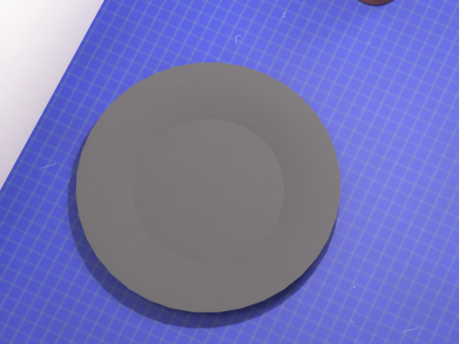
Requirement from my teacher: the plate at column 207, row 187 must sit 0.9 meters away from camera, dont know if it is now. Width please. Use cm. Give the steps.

Distance: about 165.1 cm
Edges: (76, 187), (339, 187)
Size in the image = 339 - 76 = 263 px
Focal length: about 1880 px
Physical size = distance * size in the image / focal length = 165.1 * 263 / 1880 = 23.1 cm
